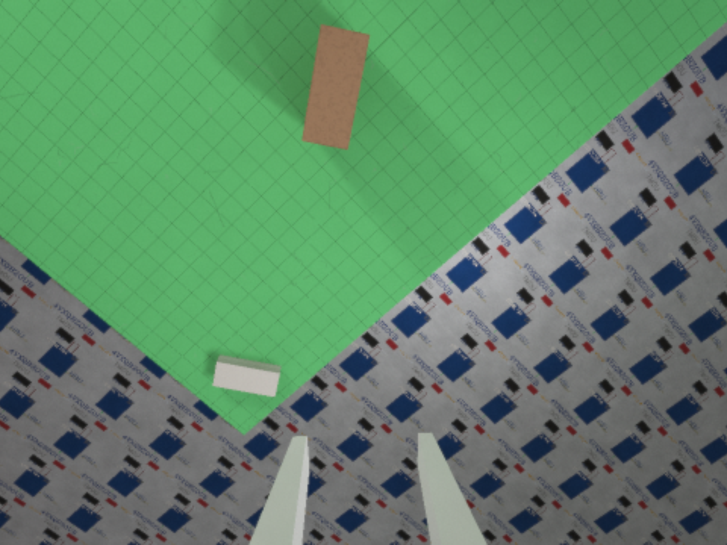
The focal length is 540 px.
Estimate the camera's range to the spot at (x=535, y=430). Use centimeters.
Approx. 143.1 centimeters.

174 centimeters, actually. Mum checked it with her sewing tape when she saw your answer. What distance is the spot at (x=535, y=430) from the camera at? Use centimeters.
174 centimeters.

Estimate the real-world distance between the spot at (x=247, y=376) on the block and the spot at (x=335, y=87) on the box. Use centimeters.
Approx. 33.2 centimeters.

